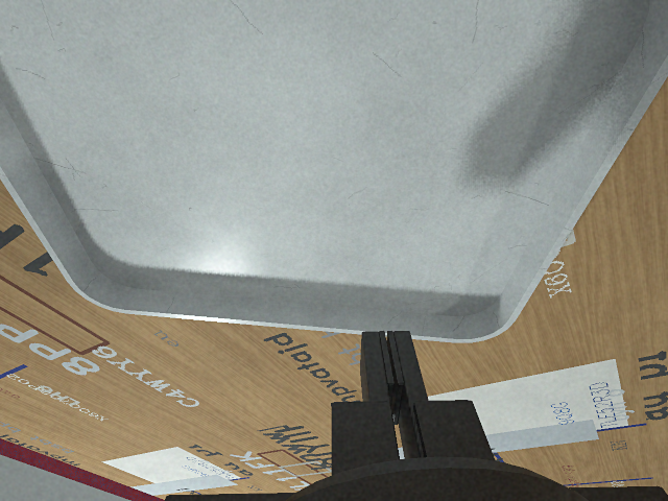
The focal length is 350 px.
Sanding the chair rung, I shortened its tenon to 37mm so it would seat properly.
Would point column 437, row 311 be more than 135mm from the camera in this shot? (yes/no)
yes
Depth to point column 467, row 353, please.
approx. 206mm
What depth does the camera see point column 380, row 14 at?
approx. 98mm
